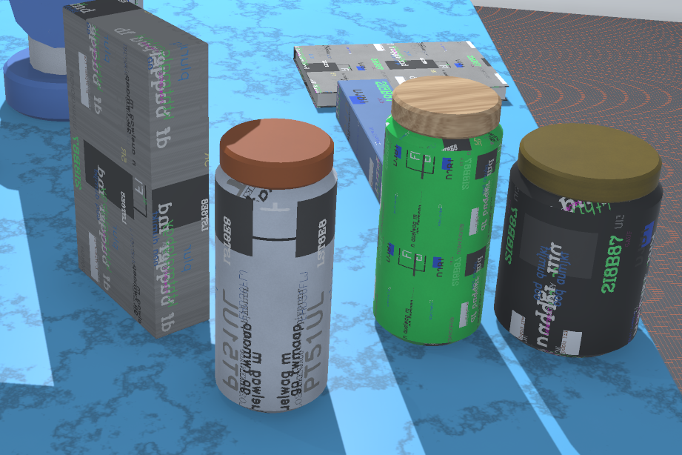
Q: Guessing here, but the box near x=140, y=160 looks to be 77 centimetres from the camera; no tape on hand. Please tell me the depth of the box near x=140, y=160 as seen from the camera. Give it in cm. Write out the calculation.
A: Actual span ≈ 19.9 cm
Opposite edges: (133, 3), (154, 336)
Span in the image = √((154 − 133)² + (336 − 3)²) = 334 px
Focal length ≈ 1150 px
Distance from the camera = focal length × actual span ÷ span in the image = 1150 × 19.9 ÷ 334 = 68.5 cm
